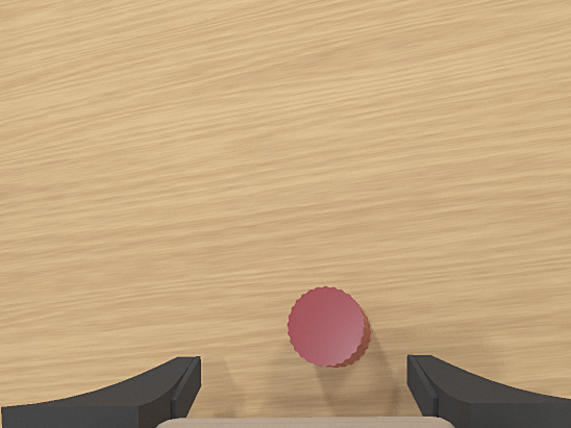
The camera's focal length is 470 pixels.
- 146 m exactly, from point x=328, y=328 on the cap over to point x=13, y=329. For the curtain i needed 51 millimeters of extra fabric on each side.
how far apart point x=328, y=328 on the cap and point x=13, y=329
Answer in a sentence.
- That 146 m doesn't fit this picture. I'd estimate 146 millimeters.
